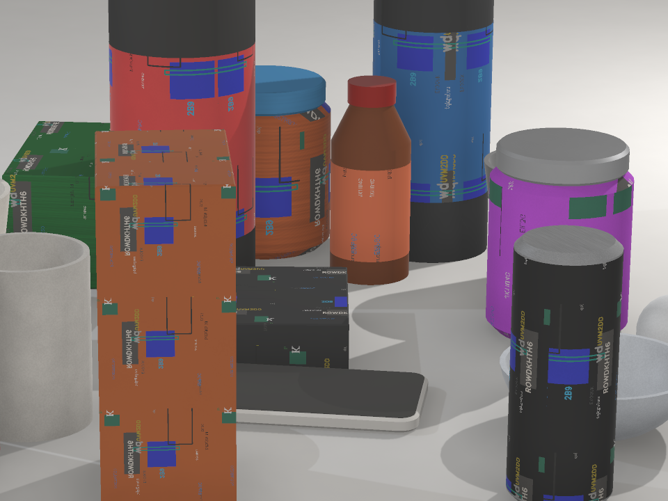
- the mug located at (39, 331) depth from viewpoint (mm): 1324
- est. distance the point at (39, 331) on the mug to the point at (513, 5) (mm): 1129
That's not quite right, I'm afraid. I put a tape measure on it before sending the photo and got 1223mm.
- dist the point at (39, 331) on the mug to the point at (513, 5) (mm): 1223
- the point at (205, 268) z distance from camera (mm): 1288
